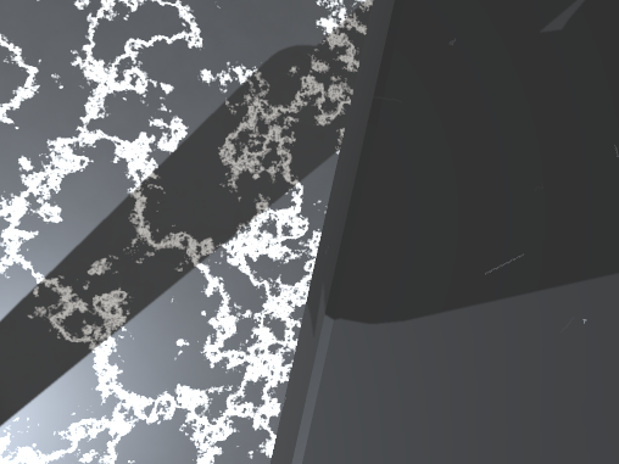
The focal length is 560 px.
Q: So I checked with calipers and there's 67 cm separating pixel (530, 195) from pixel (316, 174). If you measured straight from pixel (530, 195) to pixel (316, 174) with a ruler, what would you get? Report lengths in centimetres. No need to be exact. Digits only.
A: 67
